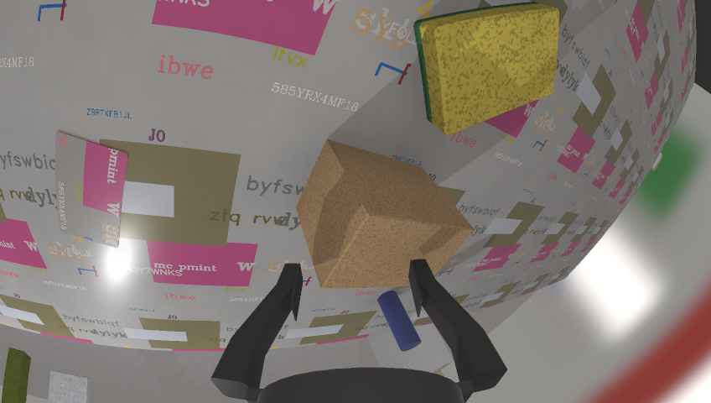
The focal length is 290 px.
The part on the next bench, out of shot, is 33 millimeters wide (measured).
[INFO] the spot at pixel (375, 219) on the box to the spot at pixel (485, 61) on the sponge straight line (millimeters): 116
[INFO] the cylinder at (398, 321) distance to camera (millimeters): 307
